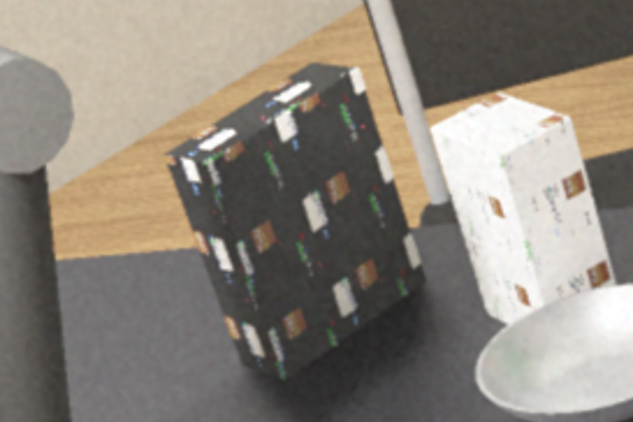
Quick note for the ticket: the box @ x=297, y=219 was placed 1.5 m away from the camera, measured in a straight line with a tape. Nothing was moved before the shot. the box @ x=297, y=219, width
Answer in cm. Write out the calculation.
Distance from the camera ≈ 150.0 cm, as given
Endpoints: (201, 257), (395, 184)
Span in the image = √((395 - 201)² + (257 - 184)²) = 207 px
Focal length ≈ 2070 px
Real span = distance from the camera × span in the image / focal length = 150.0 × 207 / 2070 = 15.0 cm
